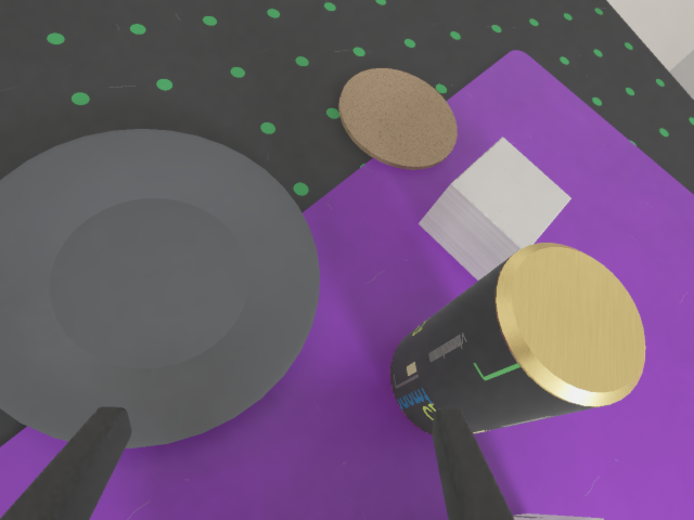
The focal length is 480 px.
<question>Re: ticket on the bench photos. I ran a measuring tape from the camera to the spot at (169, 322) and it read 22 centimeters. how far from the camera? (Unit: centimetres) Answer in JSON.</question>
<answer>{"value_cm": 22}</answer>
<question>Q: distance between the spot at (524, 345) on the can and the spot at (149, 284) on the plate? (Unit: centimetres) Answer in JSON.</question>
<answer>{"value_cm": 17}</answer>
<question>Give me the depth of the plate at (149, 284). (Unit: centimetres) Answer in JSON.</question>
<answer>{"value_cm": 22}</answer>
